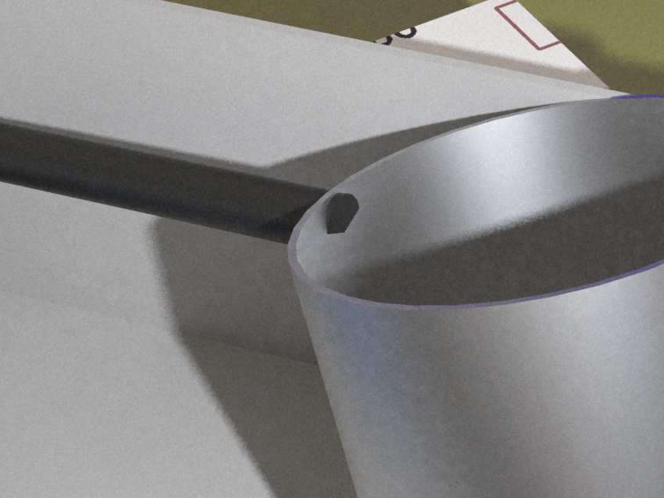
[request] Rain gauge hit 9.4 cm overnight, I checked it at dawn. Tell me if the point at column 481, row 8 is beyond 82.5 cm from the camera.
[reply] Yes.
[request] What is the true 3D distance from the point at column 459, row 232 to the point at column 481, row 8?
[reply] approx 14.8 cm
